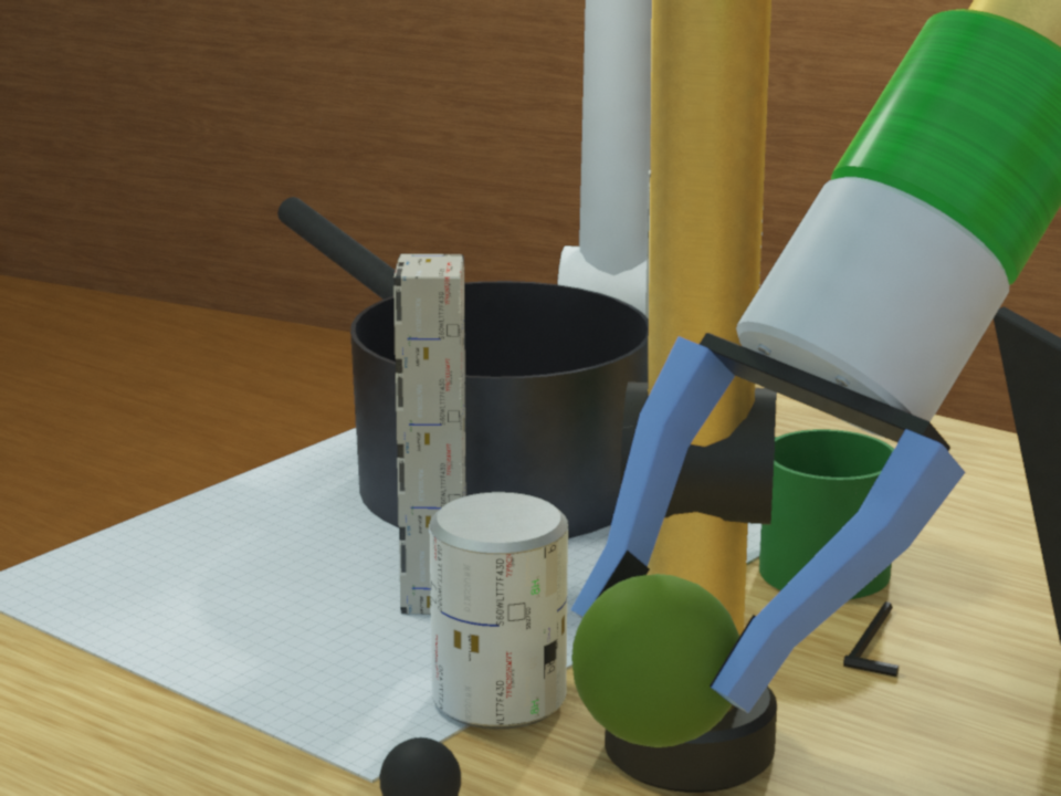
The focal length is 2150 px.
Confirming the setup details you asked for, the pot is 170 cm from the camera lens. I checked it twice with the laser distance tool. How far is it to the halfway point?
85 cm.

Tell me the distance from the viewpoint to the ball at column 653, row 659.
About 86.4 cm.

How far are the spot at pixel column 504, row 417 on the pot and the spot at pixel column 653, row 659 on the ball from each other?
About 84.3 cm.

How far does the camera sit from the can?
About 142.5 cm.

